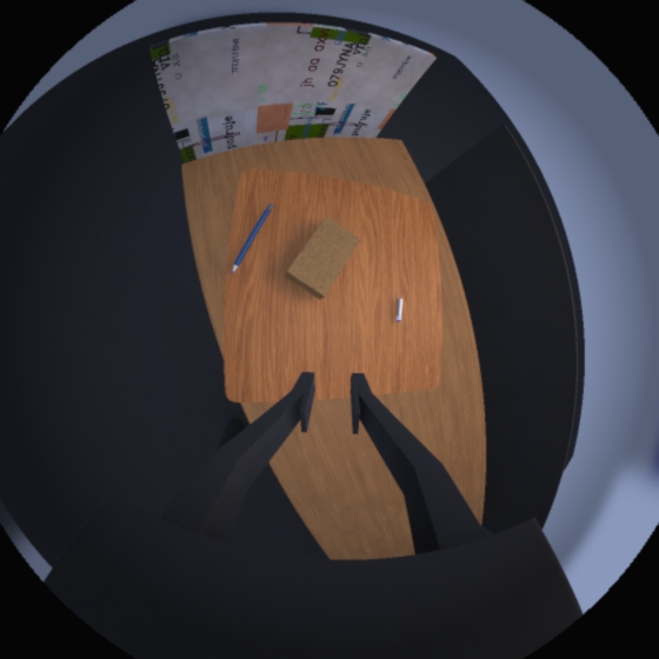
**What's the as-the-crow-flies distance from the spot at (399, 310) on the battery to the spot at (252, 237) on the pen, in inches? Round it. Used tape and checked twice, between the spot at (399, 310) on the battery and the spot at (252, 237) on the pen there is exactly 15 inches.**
15 inches.

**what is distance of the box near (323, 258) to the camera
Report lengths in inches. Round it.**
19 inches.

